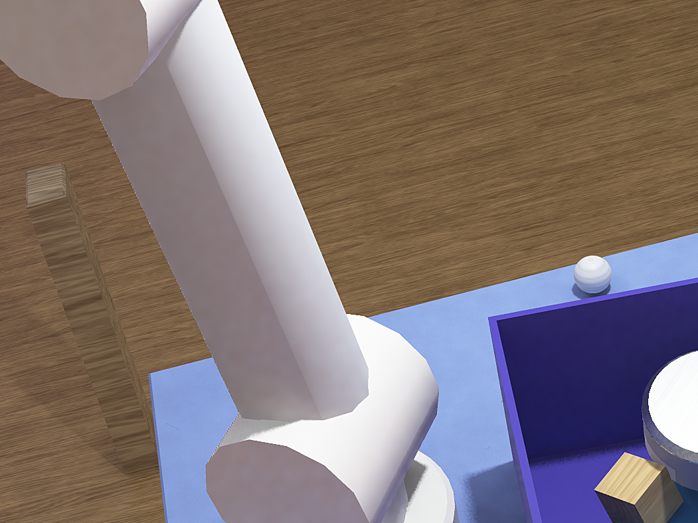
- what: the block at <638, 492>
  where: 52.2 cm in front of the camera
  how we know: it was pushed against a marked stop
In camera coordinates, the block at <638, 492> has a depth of 52.2 cm.
